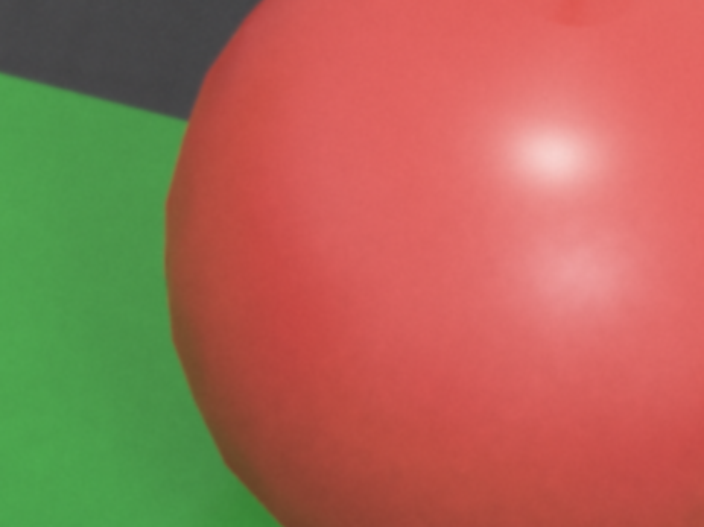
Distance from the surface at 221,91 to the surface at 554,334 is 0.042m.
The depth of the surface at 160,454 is 0.37m.
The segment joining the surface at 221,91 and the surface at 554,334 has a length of 0.042m.
